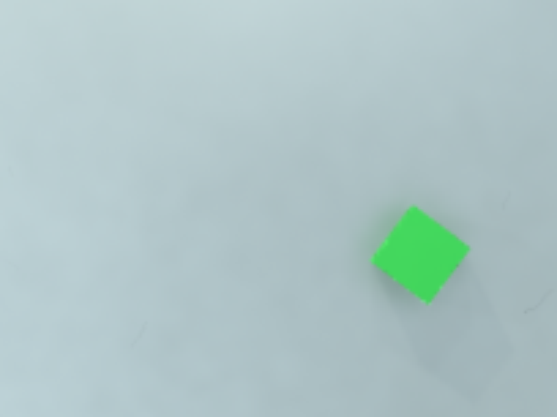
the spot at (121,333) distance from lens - 39.8cm.
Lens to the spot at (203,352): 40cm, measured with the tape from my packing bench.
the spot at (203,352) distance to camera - 40cm.
